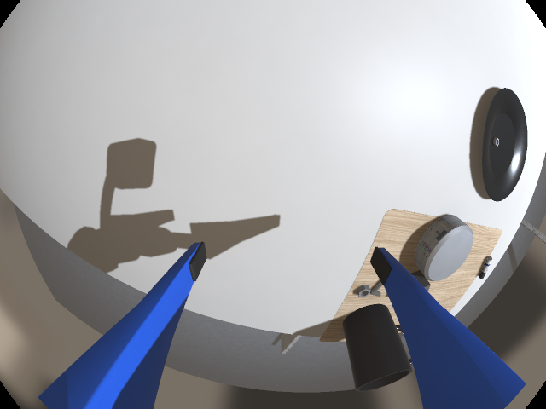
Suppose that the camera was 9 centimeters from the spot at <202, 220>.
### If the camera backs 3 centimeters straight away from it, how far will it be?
12 centimeters

